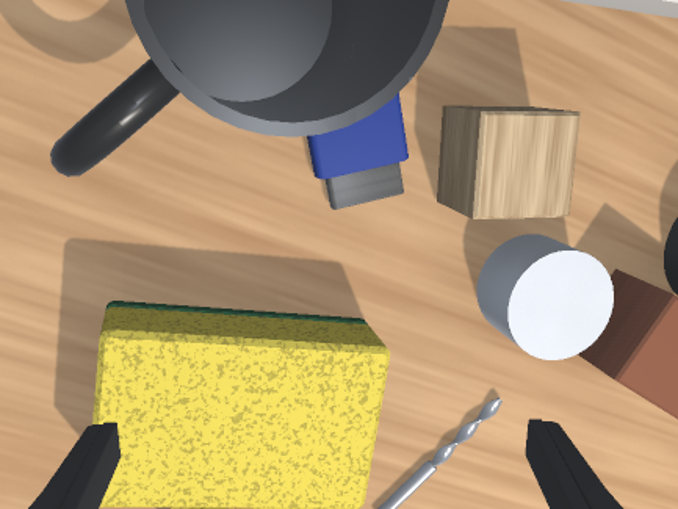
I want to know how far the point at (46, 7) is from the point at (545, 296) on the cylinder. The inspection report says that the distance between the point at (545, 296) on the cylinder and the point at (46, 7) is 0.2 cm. That 0.2 cm doesn't fit this picture. I'd estimate 0.195 meters.
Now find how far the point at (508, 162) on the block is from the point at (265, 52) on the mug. 0.088 meters.
